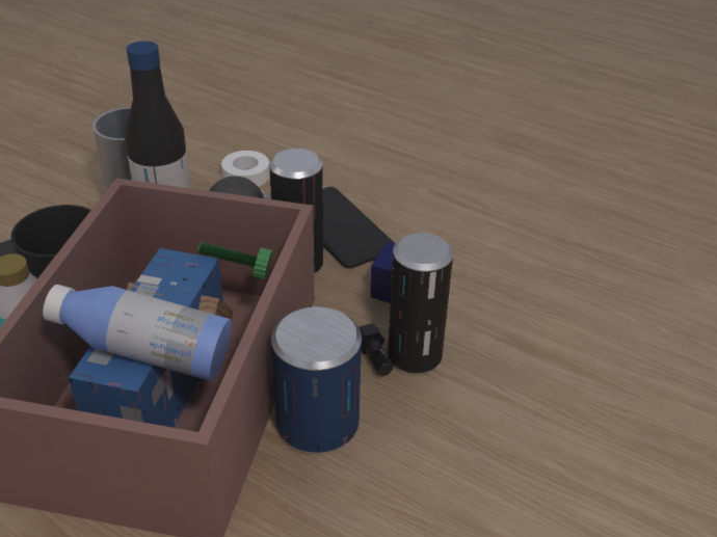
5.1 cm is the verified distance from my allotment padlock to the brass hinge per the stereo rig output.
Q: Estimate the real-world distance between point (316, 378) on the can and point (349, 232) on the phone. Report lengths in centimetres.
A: 32.7 cm
